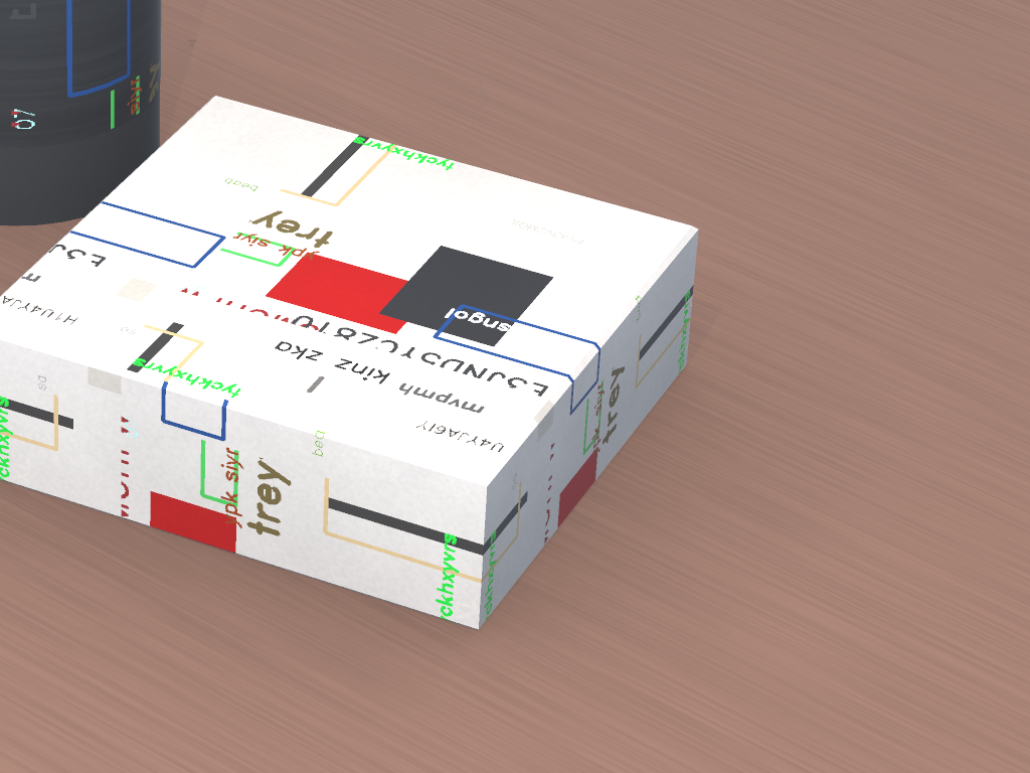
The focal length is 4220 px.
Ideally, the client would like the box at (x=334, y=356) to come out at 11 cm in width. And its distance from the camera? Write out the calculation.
Actual span ≈ 9.2 cm
Edges: (42, 257), (626, 441)
Span in the image = √((626 − 42)² + (441 − 257)²) = 612 px
Distance from the camera = focal length × actual span ÷ span in the image = 4220 × 9.2 ÷ 612 = 63.4 cm
